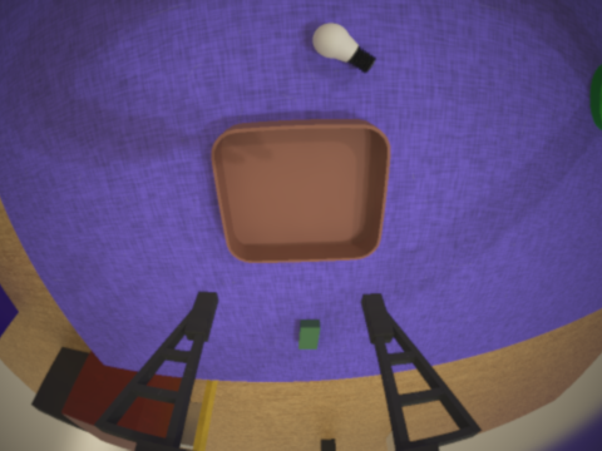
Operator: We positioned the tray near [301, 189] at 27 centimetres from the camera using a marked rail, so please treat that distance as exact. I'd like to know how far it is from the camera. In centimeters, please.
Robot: 27
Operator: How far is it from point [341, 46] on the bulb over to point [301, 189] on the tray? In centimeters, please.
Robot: 13.6
